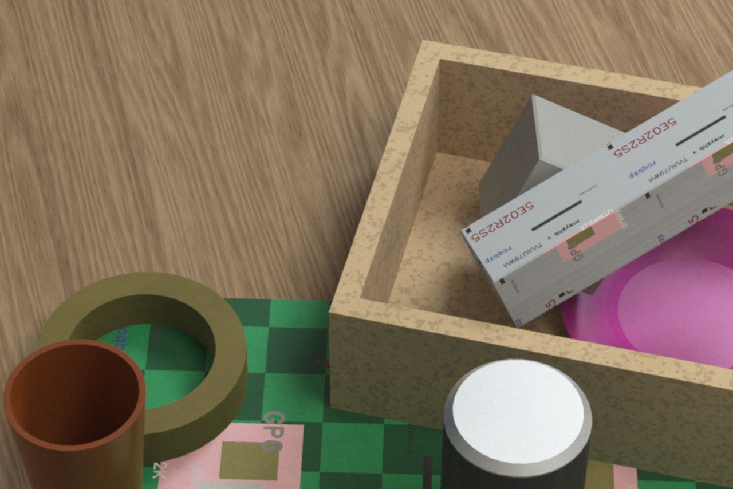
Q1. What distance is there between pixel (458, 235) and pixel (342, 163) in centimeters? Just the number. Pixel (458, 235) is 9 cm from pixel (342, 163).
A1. 9

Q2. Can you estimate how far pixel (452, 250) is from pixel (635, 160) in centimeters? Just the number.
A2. 15.6

